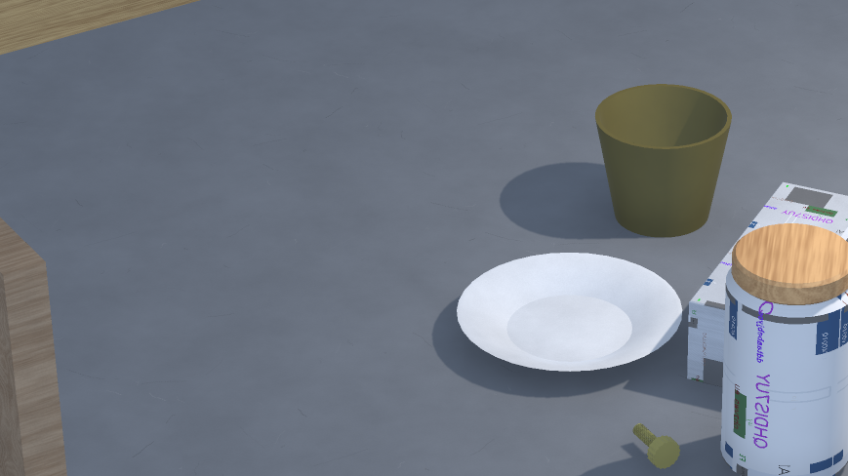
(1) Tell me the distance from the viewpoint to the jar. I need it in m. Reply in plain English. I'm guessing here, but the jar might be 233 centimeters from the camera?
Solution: Its depth is about 1.88 m.
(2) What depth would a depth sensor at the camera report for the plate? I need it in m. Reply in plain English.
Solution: 2.1 m, roughly.
